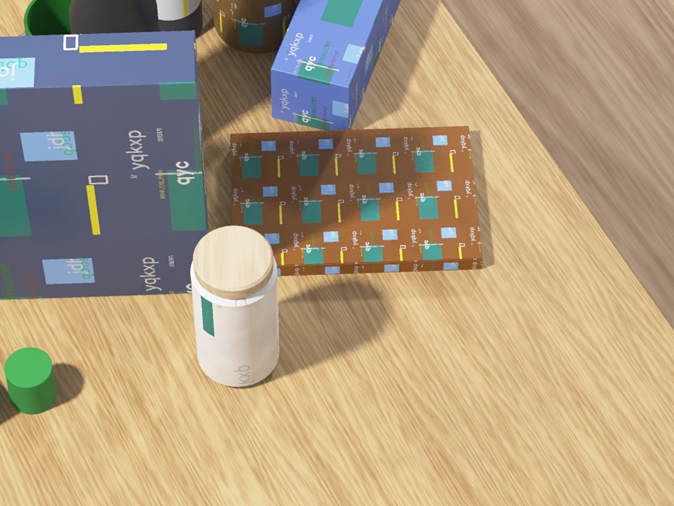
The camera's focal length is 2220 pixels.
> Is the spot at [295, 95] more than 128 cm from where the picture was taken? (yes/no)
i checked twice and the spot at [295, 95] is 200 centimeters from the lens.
Yes.
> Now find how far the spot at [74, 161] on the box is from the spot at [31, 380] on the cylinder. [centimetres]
About 19 cm.
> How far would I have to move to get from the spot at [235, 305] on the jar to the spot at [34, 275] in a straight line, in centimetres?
About 22 cm.
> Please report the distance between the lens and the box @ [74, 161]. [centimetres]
About 176 cm.
